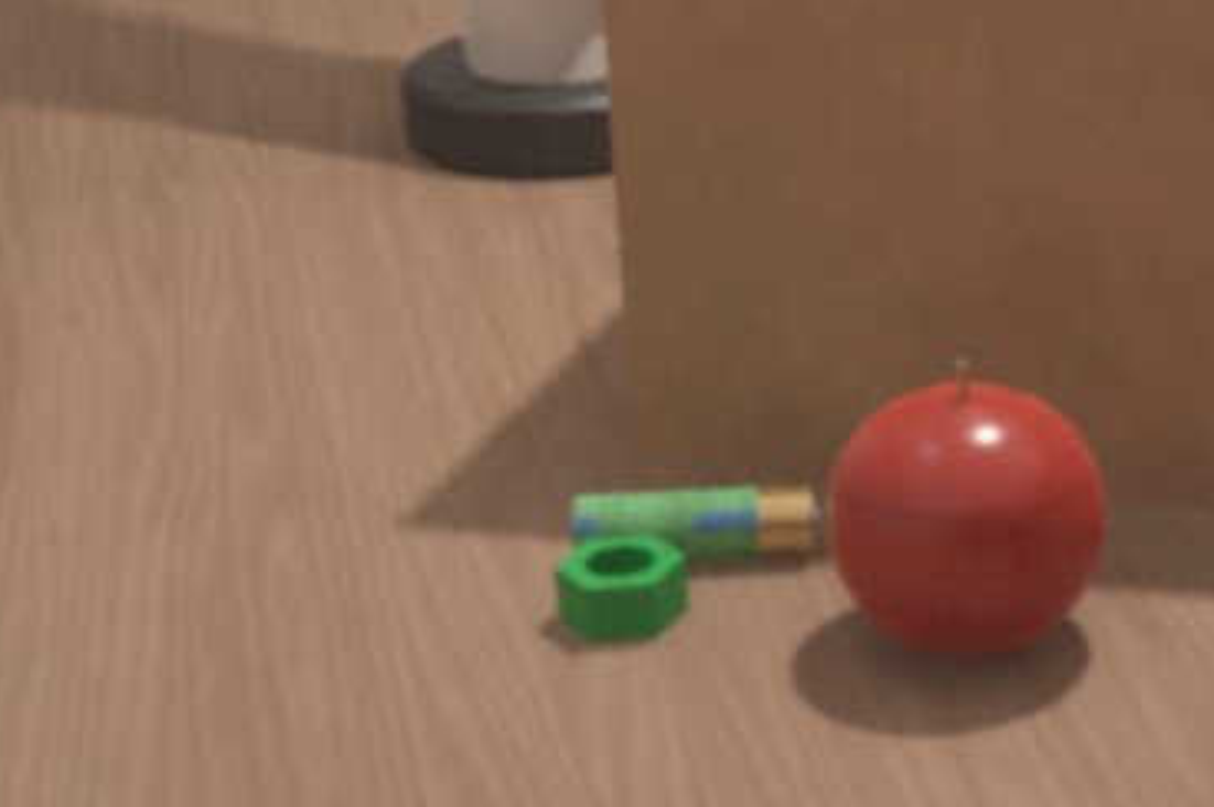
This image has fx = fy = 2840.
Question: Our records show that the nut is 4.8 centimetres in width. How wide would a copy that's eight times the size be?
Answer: 38.4 centimetres

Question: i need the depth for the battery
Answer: 110.8 centimetres

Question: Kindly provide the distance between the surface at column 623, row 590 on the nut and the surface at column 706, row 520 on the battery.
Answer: 6.3 centimetres

